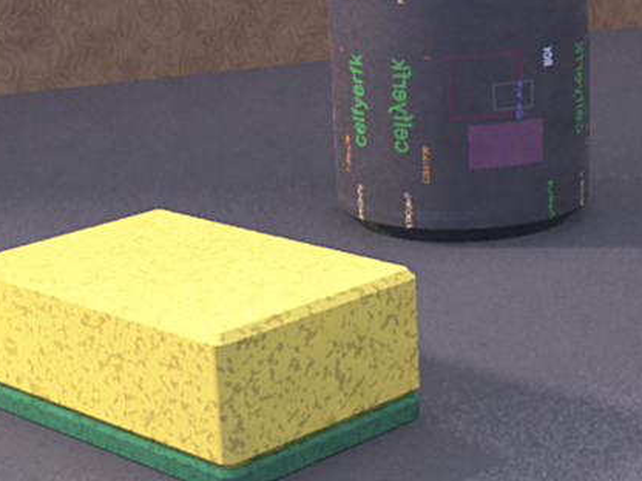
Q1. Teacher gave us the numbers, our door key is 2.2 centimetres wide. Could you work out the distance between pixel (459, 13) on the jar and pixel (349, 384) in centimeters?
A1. 16.7 centimetres.

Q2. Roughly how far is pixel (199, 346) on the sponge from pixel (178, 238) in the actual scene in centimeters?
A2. 7.2 centimetres.

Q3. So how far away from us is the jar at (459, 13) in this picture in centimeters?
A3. 50.1 centimetres.

